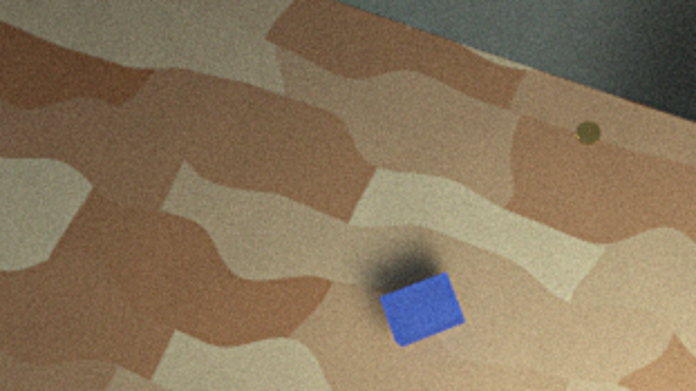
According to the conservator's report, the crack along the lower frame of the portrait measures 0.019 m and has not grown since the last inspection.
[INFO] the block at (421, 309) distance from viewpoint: 0.435 m.
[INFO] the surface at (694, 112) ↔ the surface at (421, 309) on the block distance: 1.129 m.
